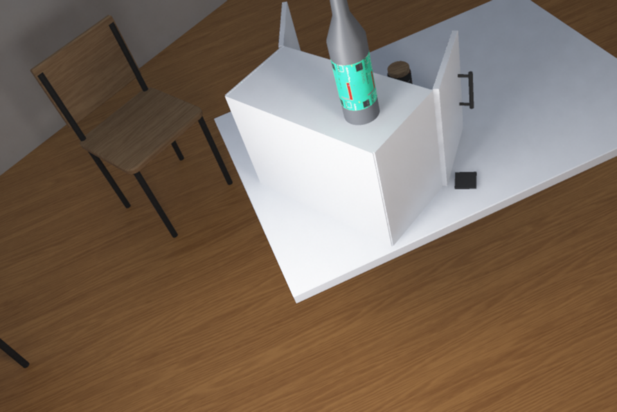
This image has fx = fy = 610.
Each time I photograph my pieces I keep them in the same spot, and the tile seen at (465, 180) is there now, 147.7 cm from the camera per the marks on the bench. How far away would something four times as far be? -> Going by the figure you gave, it's 590.8 cm.
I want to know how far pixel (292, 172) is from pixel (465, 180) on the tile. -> It comes to 42.4 cm.
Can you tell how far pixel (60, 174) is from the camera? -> 336 cm.
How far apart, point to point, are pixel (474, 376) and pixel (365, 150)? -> It comes to 120 cm.
